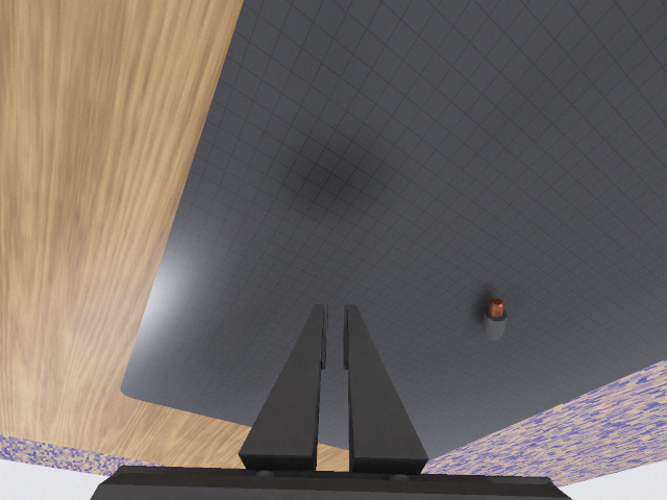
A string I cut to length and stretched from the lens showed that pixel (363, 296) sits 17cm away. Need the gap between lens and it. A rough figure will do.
17cm
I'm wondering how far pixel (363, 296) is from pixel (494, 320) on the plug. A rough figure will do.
Approx. 8cm
